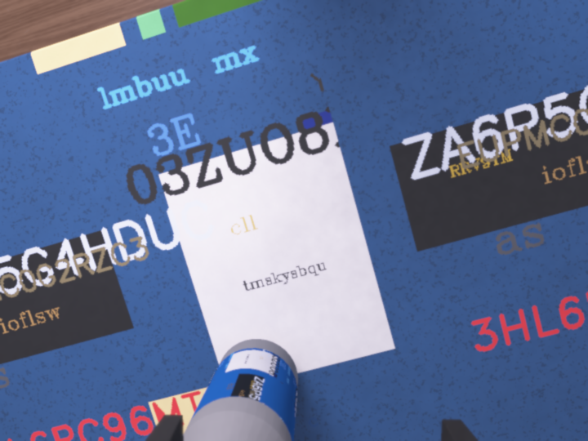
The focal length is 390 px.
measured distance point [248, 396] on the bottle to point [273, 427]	20 mm
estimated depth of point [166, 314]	268 mm
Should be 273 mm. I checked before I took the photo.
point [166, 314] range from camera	273 mm
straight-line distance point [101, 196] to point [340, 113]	171 mm
